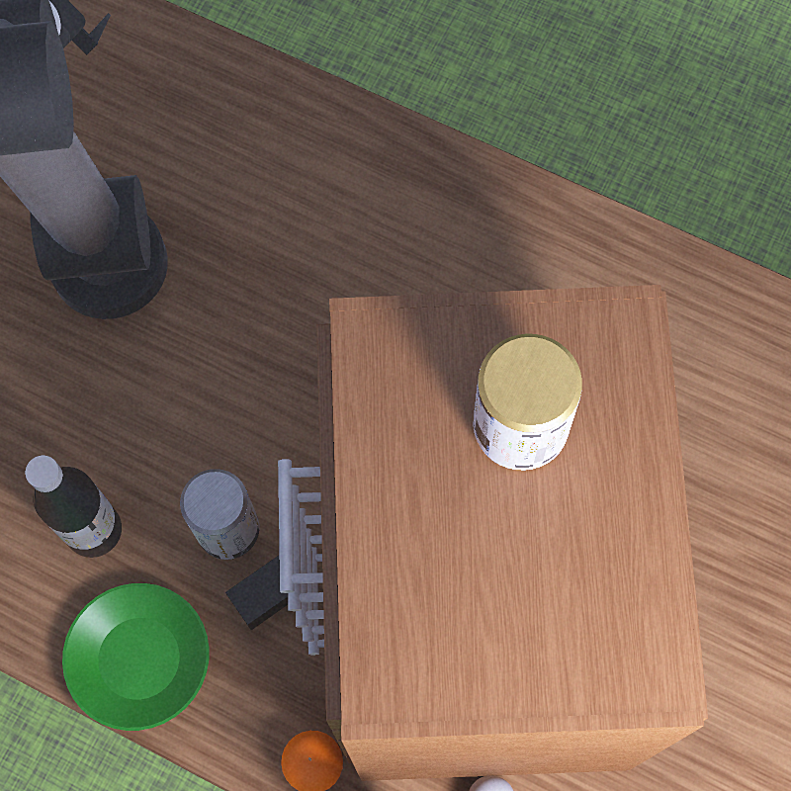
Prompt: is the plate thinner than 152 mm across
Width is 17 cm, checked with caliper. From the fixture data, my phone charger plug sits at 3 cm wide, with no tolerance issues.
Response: nope

